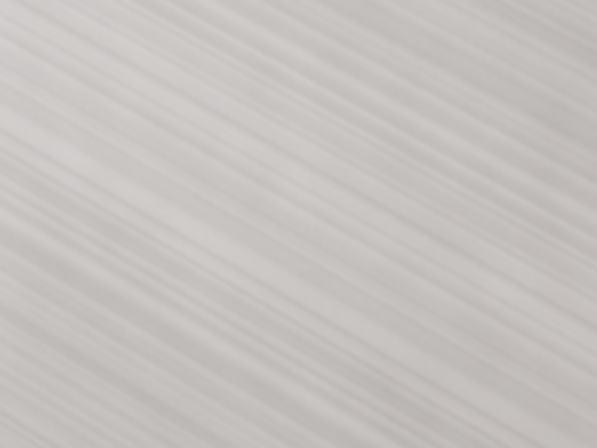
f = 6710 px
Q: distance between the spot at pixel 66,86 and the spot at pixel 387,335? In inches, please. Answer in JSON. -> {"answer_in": 2.9}
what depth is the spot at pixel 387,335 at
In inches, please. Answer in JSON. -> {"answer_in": 40.1}
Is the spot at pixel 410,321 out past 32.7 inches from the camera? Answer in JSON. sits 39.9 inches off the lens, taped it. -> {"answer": true}
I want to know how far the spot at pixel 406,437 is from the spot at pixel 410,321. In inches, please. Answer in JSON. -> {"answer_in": 0.9}
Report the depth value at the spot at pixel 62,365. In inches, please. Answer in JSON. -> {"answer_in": 43.1}
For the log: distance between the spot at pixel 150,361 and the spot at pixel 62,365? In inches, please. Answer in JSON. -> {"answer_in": 1}
